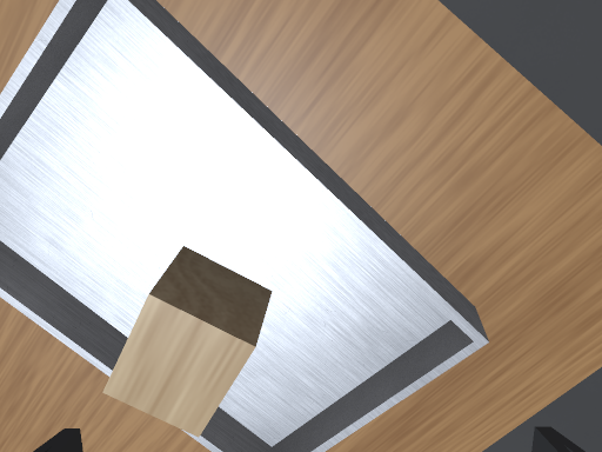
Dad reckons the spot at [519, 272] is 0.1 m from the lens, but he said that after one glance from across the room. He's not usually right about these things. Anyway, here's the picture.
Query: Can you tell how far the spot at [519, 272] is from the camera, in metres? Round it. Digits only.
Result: 0.18
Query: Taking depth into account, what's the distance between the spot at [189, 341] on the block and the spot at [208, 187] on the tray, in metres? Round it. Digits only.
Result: 0.05
